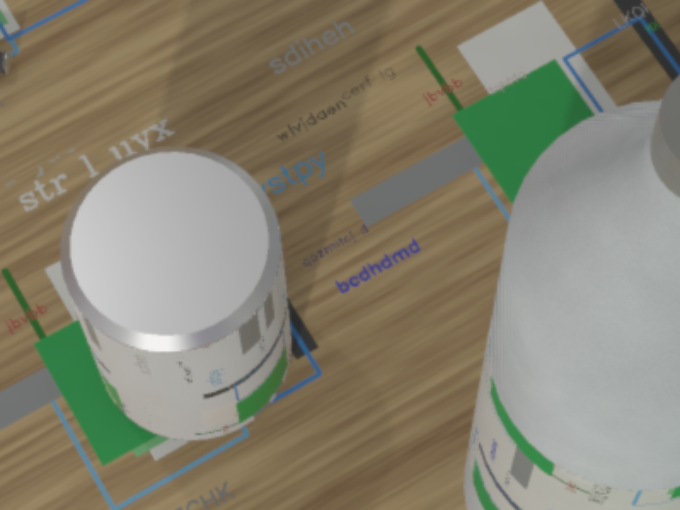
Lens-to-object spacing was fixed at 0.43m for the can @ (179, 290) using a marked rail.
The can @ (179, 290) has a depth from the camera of 0.43m.
